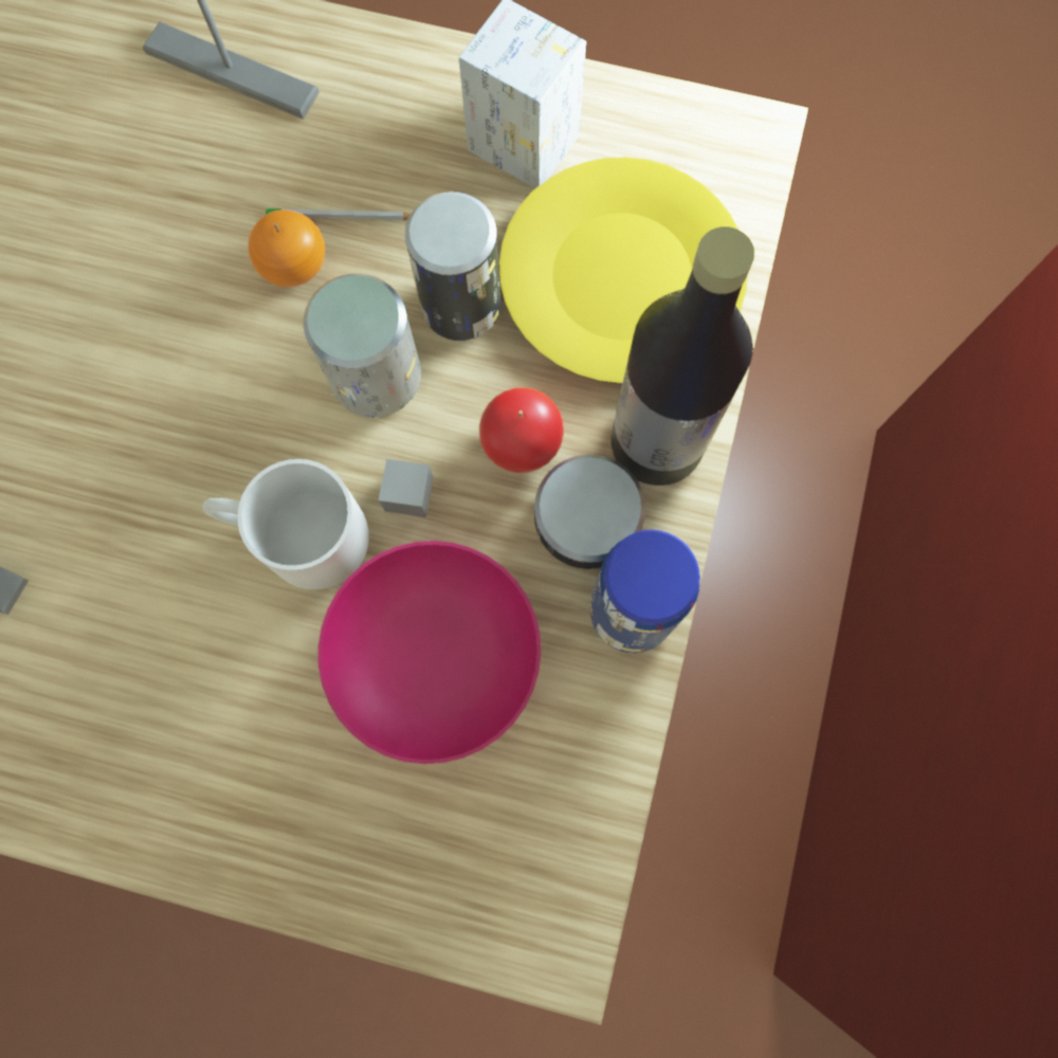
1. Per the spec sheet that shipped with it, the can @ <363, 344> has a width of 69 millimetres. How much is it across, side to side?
69 millimetres
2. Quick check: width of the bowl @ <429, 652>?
163 millimetres
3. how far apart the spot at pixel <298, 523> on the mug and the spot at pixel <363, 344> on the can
162 millimetres
